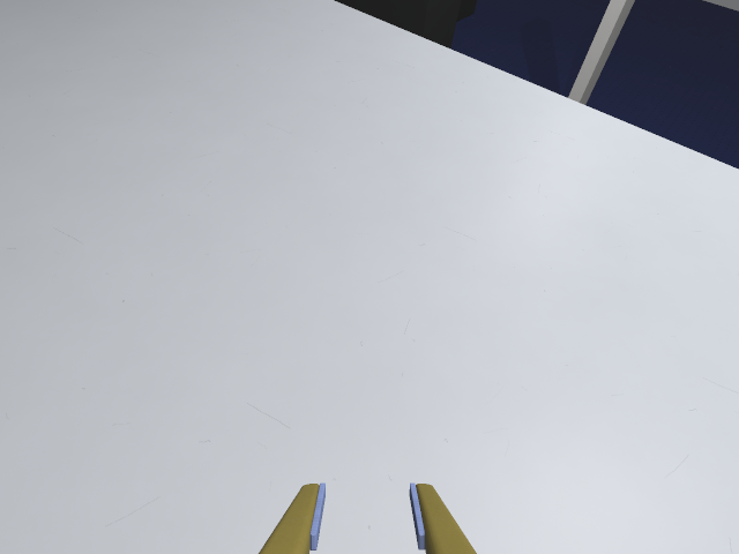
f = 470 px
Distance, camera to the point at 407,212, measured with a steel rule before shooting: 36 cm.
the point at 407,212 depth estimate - 36 cm
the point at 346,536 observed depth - 21.1 cm
